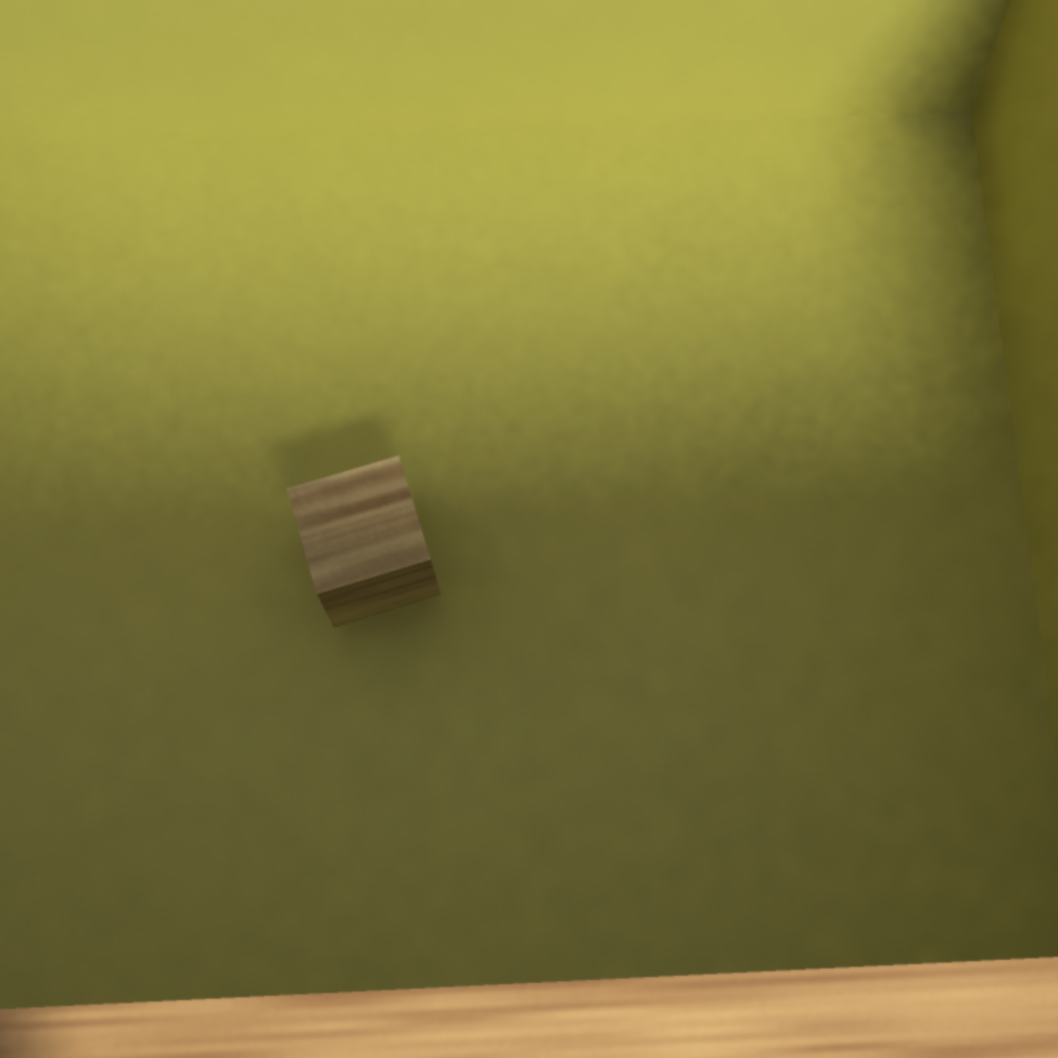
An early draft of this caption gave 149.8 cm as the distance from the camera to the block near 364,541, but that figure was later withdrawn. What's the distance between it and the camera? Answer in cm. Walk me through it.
Actual span ≈ 1.9 cm
Opposite edges: (307, 558), (418, 526)
Span in the image = √((418 − 307)² + (558 − 526)²) = 116 px
Focal length ≈ 1740 px
Distance = focal length × actual span / span in the image = 1740 × 1.9 / 116 = 28.5 cm
